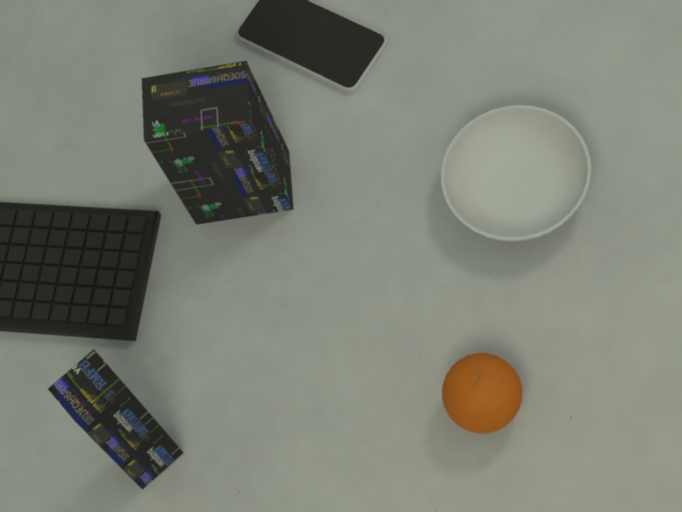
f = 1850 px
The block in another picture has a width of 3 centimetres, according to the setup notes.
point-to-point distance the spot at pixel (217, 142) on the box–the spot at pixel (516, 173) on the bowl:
29 centimetres
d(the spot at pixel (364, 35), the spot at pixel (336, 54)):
3 centimetres
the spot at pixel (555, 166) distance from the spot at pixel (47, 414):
52 centimetres
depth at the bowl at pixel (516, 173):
172 centimetres
